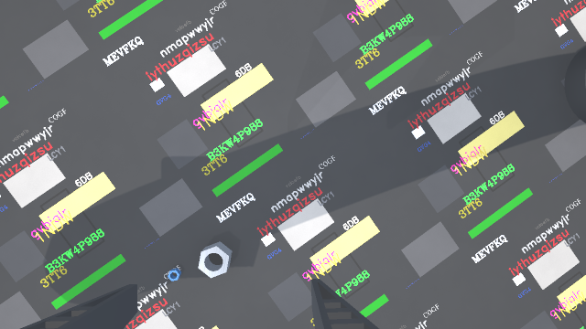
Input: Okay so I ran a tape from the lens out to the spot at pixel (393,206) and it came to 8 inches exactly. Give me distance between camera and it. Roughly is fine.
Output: 8 inches
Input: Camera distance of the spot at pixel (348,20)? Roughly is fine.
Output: 8 inches
